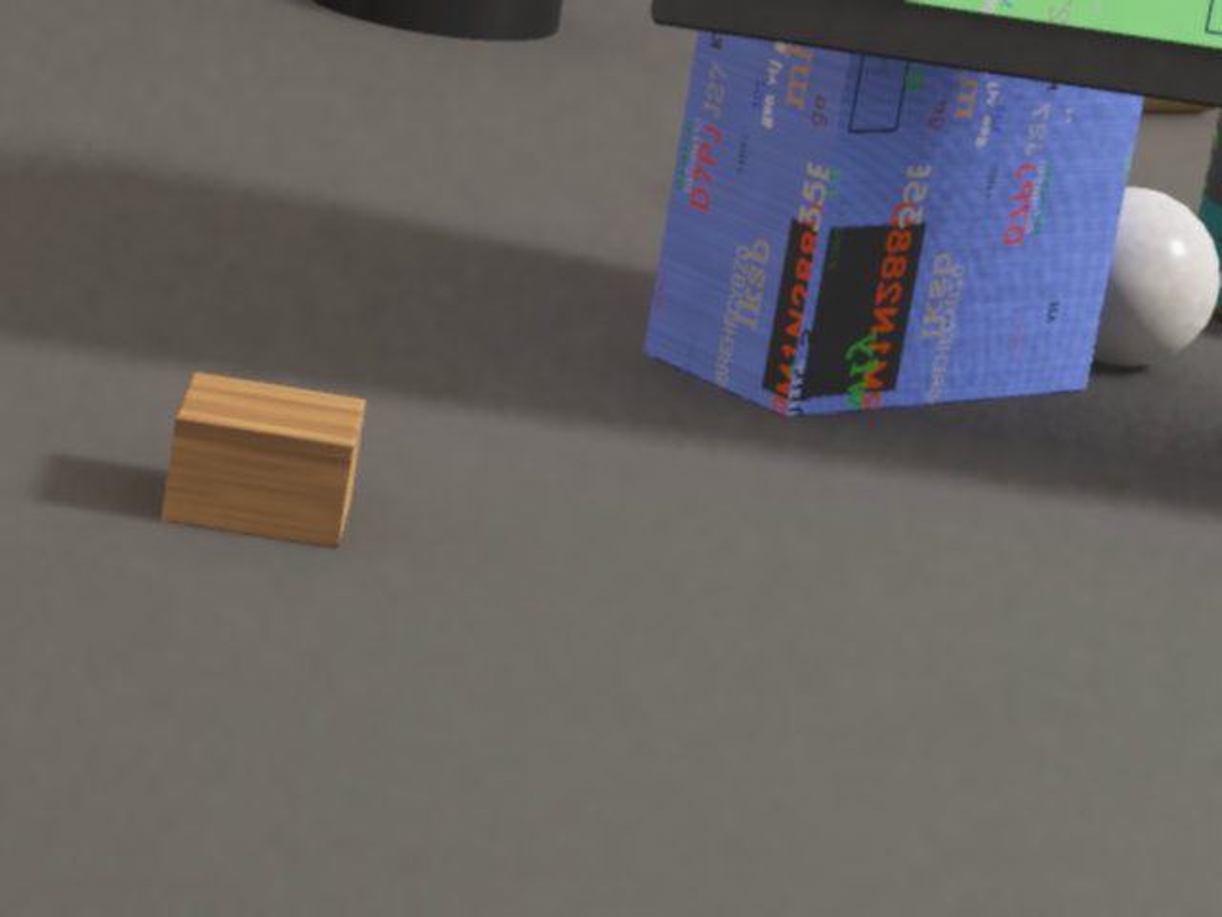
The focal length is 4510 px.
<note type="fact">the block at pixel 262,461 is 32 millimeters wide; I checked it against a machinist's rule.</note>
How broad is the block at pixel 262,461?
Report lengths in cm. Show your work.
Actual span = 3.2 cm (as stated)
No estimate is needed, so the answer is 3.2 cm.
